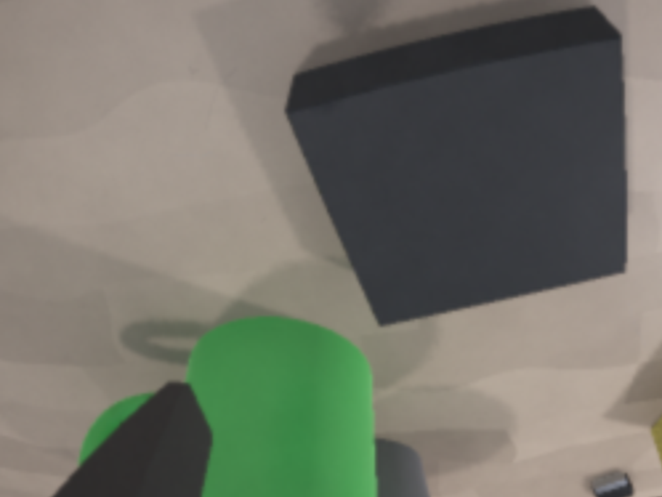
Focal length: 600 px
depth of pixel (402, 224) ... 16 cm
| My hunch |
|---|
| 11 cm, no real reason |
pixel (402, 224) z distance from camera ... 16 cm
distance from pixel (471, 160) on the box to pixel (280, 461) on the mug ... 11 cm
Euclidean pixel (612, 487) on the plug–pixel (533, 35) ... 29 cm
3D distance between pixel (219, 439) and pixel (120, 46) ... 12 cm
